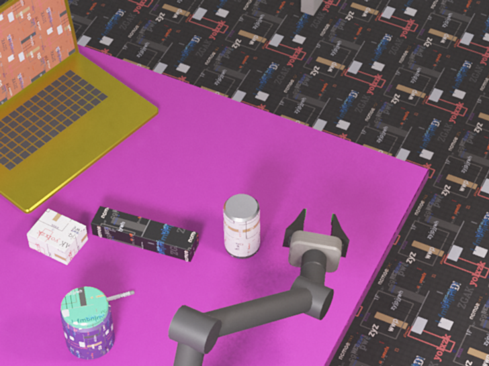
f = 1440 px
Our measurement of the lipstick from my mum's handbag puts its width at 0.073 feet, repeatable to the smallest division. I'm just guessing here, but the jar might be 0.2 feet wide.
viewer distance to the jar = 8.1 feet
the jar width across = 0.3 feet
